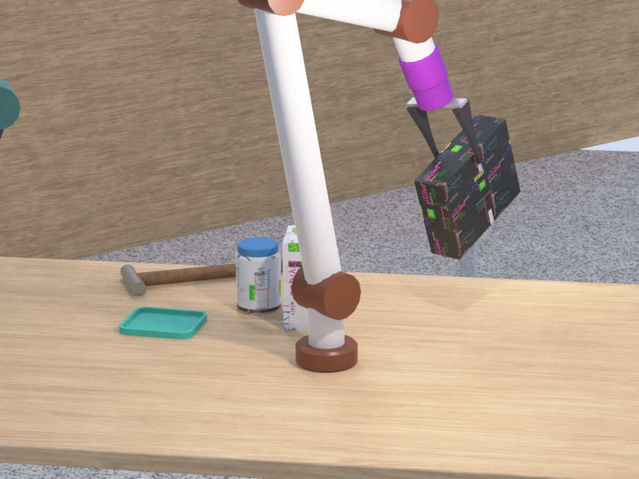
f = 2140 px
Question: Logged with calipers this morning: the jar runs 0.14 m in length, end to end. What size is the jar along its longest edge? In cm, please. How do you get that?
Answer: Actual span: about 14.0 cm (given)
Answer: 14.0 cm
